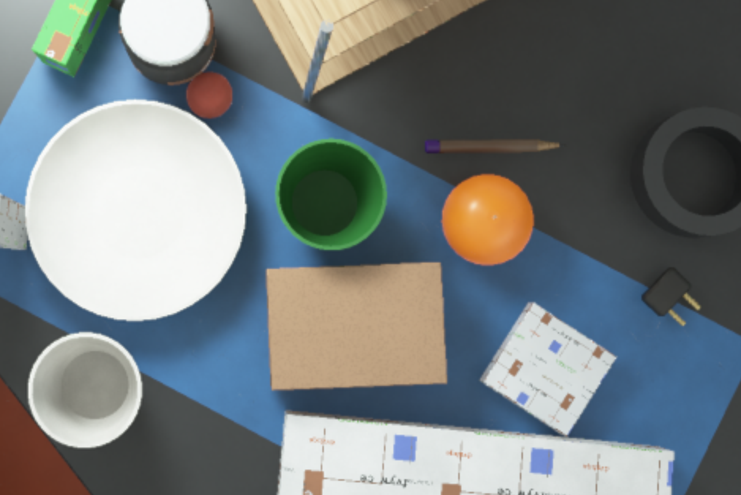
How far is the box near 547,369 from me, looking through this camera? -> 4.6 feet.
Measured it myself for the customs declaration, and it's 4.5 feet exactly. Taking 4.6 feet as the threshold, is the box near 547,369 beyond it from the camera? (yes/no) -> No.
